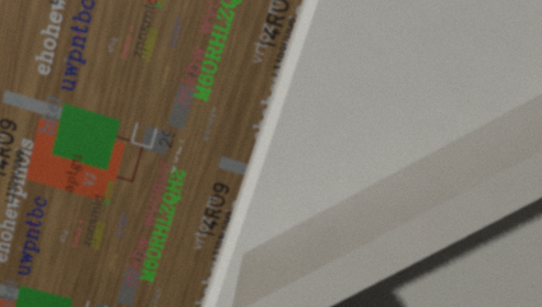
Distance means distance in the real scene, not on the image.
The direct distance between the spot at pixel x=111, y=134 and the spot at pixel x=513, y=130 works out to 73 centimetres.
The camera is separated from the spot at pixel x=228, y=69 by 80 centimetres.
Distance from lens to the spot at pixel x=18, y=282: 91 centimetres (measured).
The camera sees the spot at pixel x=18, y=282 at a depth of 91 centimetres.
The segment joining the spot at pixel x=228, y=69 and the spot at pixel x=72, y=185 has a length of 22 centimetres.
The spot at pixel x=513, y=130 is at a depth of 14 centimetres.
